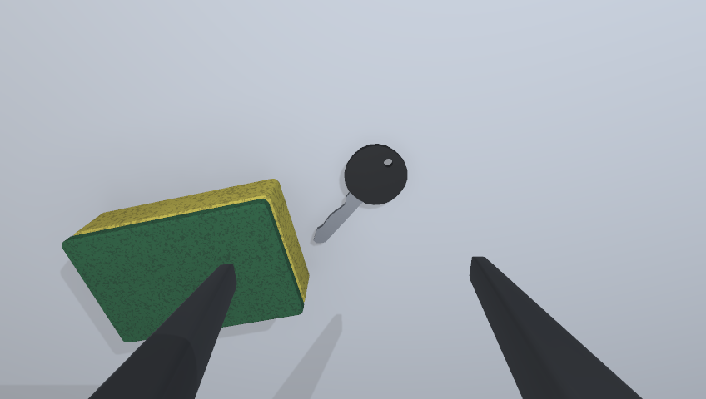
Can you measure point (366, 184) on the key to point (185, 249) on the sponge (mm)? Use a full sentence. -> Between point (366, 184) on the key and point (185, 249) on the sponge, the distance is 80 mm.
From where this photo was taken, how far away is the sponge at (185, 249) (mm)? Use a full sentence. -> The camera depth at the sponge at (185, 249) is 148 mm.
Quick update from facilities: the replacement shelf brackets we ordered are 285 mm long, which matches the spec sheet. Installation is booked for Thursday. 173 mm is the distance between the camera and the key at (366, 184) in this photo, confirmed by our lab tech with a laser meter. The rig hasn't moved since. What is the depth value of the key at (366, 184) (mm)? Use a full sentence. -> Seen from the camera, the key at (366, 184) lies at a depth of 173 mm.
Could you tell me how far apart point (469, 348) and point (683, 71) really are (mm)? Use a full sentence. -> From point (469, 348) to point (683, 71) it is 175 mm.
